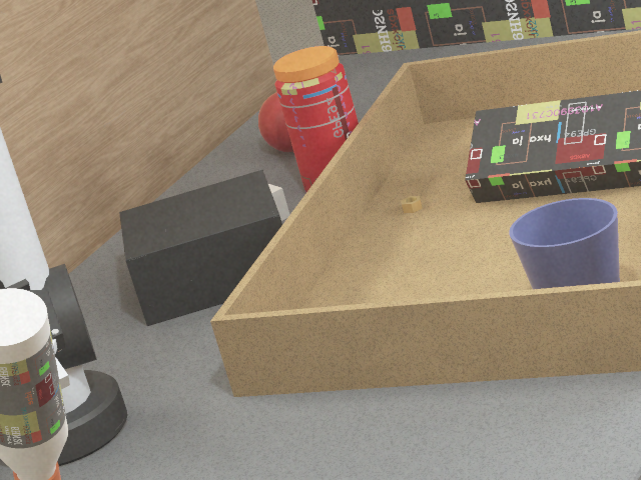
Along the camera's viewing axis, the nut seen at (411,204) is 1.82 metres out.
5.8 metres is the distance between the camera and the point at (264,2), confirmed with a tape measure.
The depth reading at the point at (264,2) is 5.8 metres.
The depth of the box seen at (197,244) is 1.73 metres.
